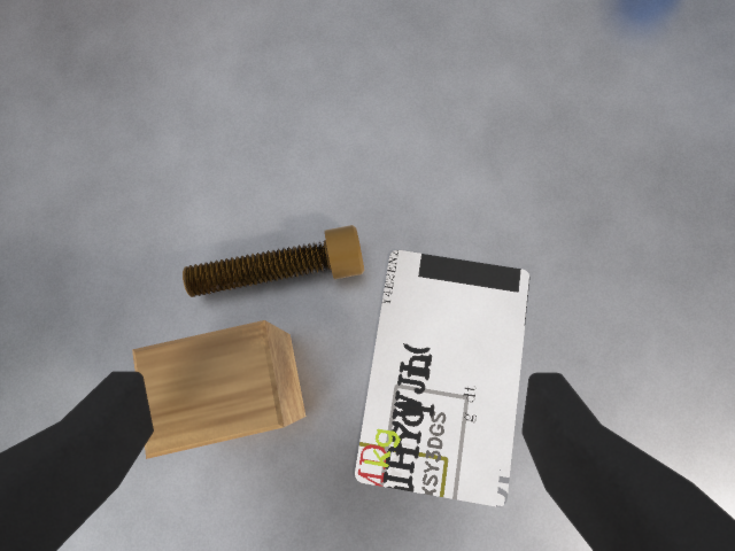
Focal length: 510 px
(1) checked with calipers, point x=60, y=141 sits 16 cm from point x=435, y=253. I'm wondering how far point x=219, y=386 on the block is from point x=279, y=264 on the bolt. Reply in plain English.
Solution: It comes to 5.5 cm.
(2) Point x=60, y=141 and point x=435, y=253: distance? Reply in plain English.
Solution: The stated value is 16 cm.
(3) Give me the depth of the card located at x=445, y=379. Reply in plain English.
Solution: That's 18.8 cm.
